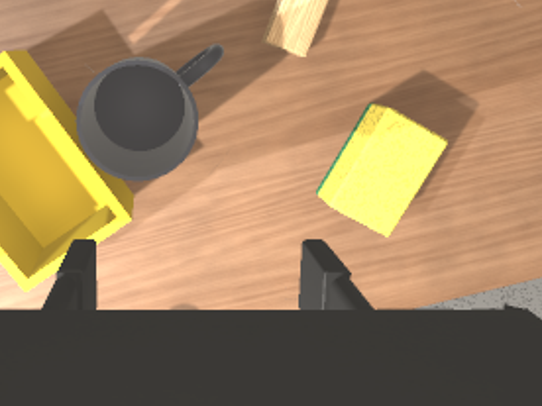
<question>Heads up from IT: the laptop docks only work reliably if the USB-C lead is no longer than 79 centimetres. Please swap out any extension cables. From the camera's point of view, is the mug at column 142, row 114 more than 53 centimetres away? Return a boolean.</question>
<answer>false</answer>
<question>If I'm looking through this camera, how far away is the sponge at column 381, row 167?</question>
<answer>43.3 centimetres</answer>
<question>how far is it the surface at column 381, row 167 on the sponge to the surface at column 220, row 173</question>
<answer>12.7 centimetres</answer>
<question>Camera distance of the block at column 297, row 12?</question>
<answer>40.2 centimetres</answer>
